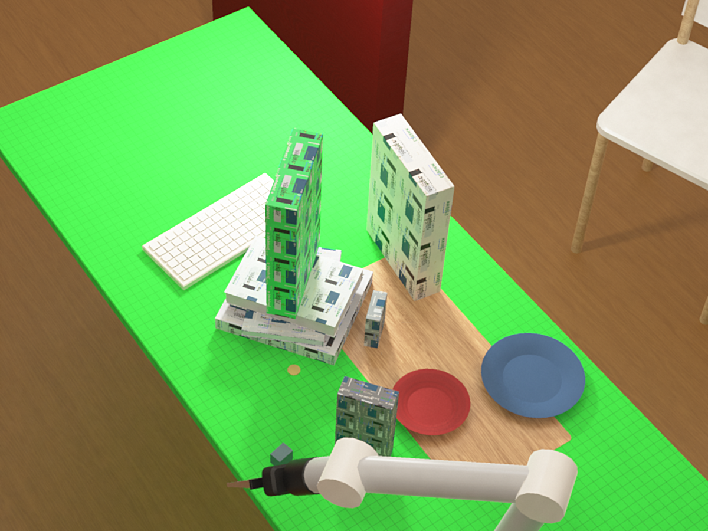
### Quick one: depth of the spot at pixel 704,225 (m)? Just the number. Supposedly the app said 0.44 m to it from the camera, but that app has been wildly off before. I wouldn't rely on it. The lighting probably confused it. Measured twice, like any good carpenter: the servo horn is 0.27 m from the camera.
3.8

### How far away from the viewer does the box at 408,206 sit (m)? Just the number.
2.52

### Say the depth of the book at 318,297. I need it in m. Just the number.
2.55

